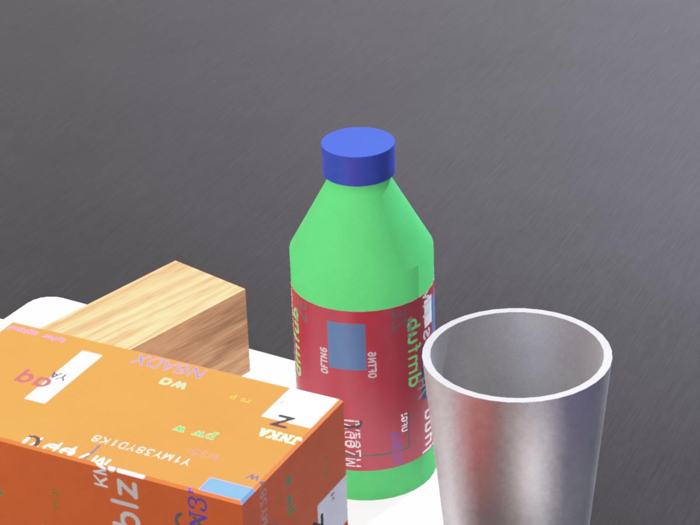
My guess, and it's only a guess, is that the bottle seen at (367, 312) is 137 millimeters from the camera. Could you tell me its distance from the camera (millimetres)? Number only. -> 887
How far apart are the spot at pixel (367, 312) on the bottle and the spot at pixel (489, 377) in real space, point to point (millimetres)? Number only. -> 66
